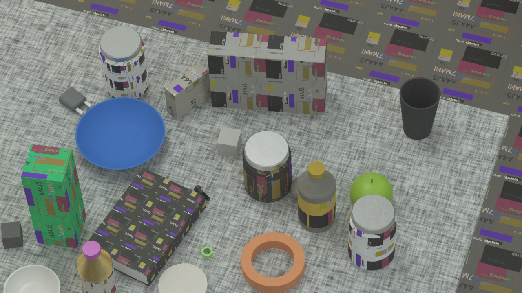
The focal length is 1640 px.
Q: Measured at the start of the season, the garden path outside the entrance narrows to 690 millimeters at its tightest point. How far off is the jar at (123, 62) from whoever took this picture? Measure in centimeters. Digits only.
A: 302
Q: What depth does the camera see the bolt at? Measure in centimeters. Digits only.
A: 297
